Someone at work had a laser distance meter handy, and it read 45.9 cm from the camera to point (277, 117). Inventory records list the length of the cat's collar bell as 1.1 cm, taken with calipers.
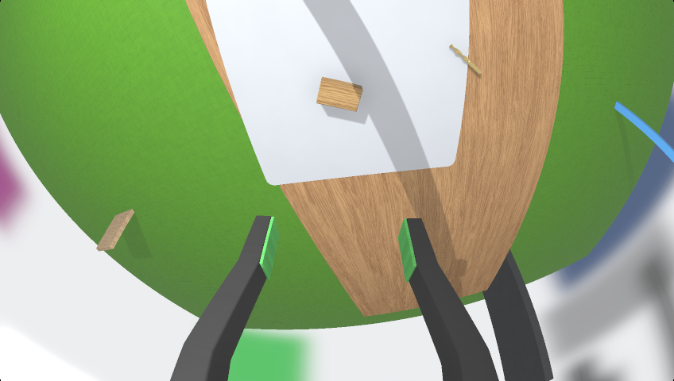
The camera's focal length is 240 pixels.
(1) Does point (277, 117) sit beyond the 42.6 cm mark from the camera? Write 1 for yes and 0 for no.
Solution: 1
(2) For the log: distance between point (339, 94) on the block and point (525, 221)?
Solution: 333.7 cm
